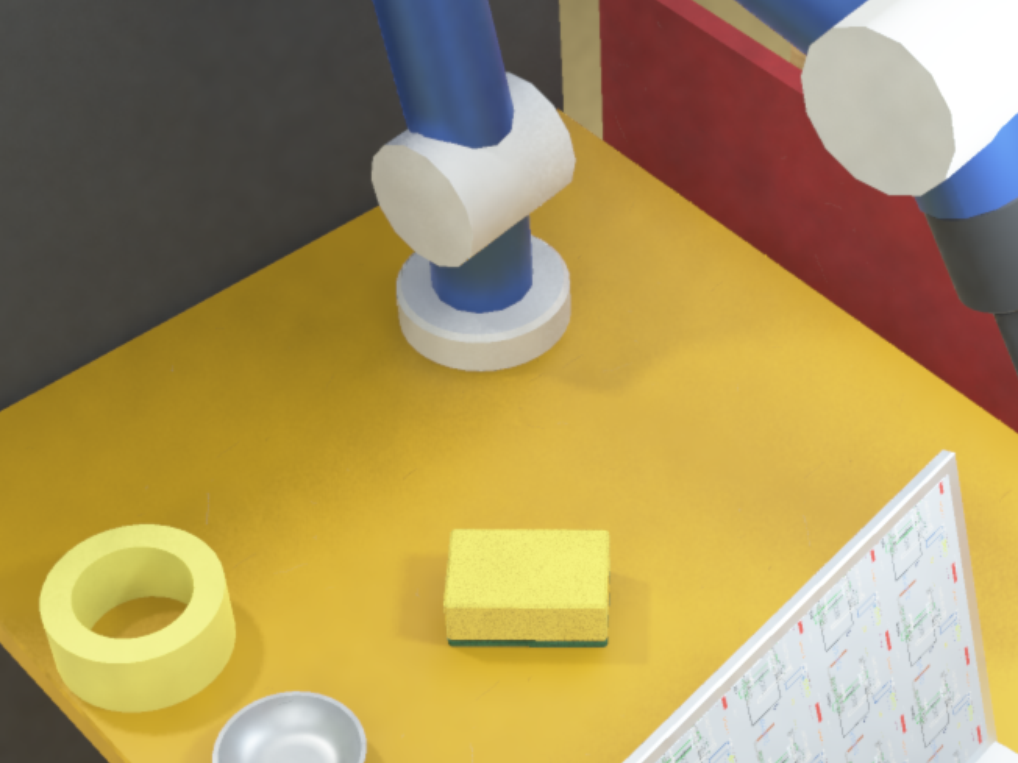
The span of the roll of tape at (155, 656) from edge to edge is 0.4 feet.
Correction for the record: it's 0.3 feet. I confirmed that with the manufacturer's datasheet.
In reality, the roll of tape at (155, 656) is 0.3 feet wide.
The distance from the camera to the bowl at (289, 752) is 3.8 feet.
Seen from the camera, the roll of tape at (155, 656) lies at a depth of 3.8 feet.
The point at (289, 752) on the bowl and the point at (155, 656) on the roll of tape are 0.3 feet apart.
